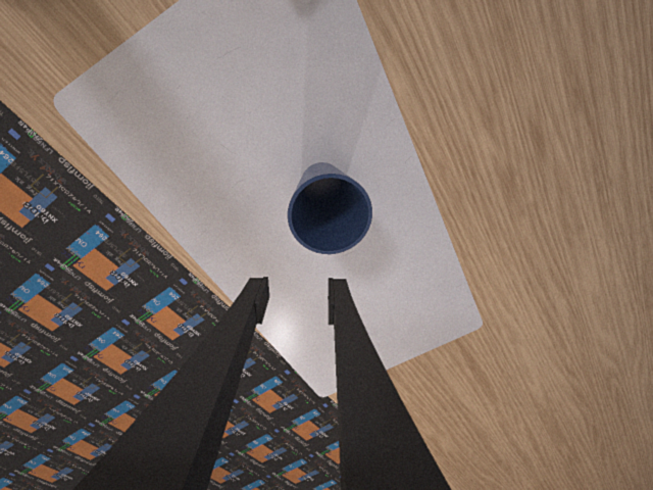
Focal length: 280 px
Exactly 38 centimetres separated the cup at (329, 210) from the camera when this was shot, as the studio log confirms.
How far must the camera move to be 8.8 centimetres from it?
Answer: 29.2 centimetres
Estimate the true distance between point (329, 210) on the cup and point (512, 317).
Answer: 42.7 centimetres
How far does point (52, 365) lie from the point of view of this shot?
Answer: 152 centimetres
